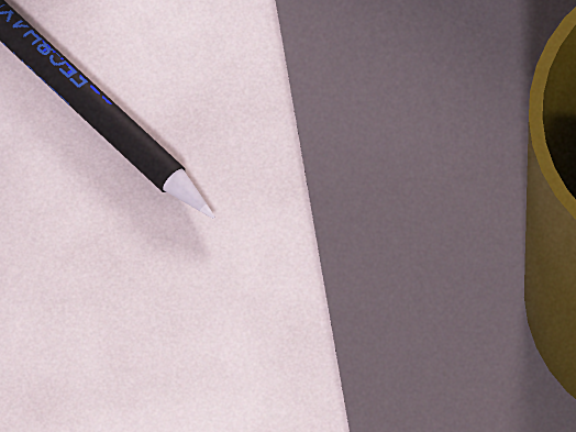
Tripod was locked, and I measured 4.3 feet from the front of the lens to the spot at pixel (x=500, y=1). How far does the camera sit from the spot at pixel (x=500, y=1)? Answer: Measured from the camera, the spot at pixel (x=500, y=1) is 4.3 feet away.
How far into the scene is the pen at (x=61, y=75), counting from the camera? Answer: The depth of the pen at (x=61, y=75) is 4.3 feet.
